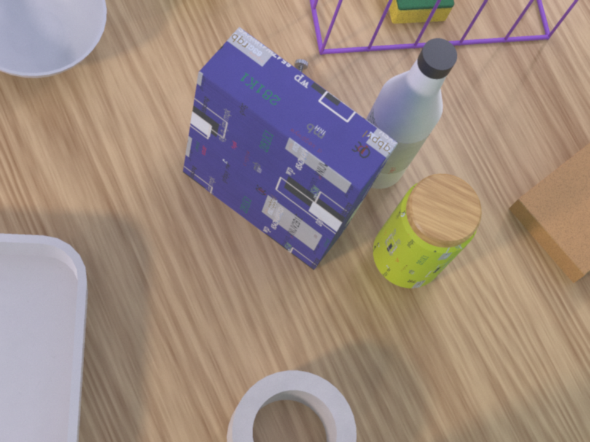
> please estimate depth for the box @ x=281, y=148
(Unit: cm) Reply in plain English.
That's 88 centimeters.
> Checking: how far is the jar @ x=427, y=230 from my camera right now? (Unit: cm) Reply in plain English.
It's 93.3 centimeters away.
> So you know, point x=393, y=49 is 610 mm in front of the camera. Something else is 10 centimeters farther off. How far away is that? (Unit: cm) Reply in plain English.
That would be 71 centimeters.
